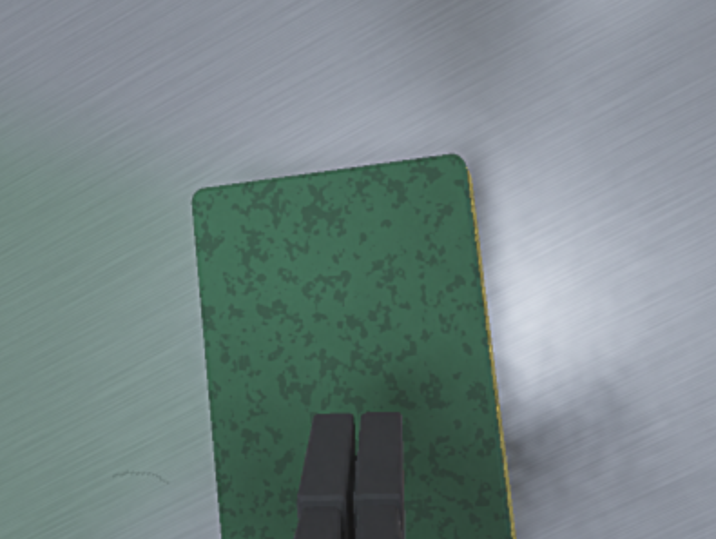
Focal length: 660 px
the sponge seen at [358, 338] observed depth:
5.7 inches
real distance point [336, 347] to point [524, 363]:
2 inches
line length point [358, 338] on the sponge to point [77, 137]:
4.1 inches
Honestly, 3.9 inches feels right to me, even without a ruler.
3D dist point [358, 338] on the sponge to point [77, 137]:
4.1 inches
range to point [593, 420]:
6.3 inches
